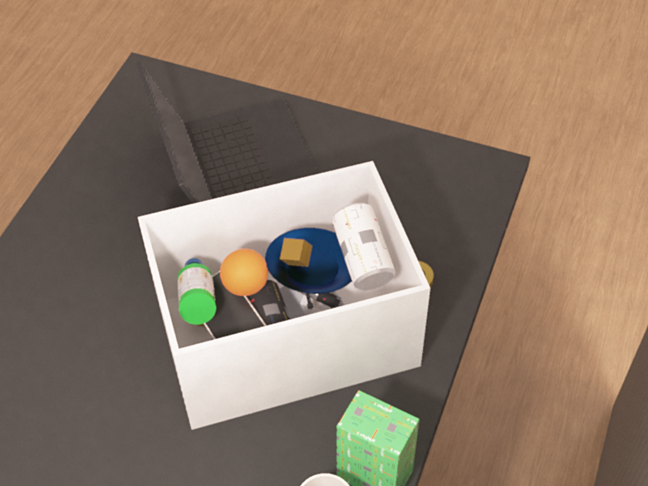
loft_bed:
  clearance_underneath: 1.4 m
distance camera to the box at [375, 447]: 1.4 m
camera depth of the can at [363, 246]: 1.6 m
